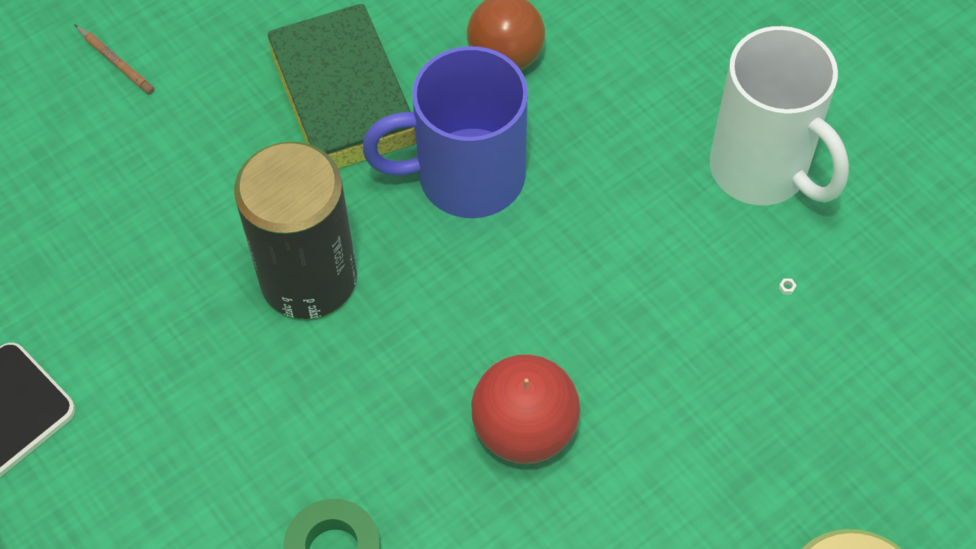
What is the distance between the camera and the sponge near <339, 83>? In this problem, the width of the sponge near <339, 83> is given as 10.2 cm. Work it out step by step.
True size ≈ 10.2 cm, as given
Edges: (291, 105), (391, 66)
Size in the image = √((391 - 291)² + (105 - 66)²) = 107 px
Focal length ≈ 1550 px
Depth = focal length · true size / size in the image = 1550 · 10.2 / 107 = 147.8 cm
